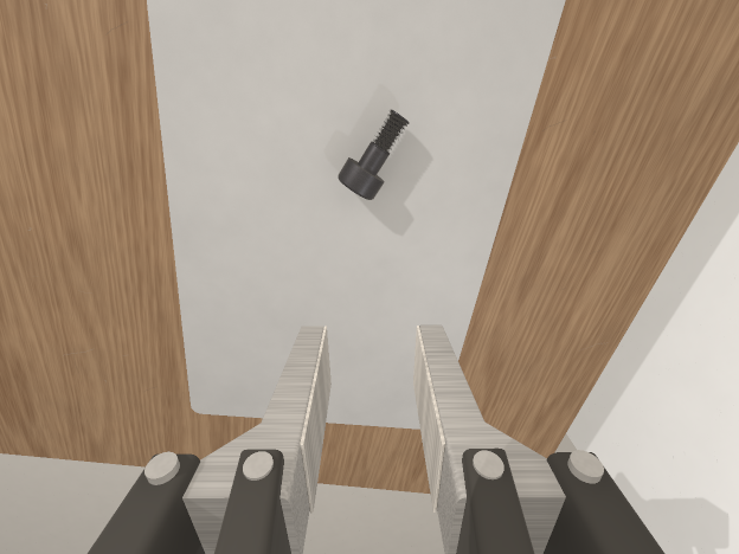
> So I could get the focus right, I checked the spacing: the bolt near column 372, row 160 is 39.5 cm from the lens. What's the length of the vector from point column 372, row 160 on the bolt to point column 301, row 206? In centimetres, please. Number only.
11.6
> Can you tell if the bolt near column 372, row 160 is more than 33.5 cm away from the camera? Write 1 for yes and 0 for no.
1
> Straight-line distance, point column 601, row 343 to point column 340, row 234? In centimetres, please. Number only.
45.8
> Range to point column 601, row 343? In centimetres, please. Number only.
56.3
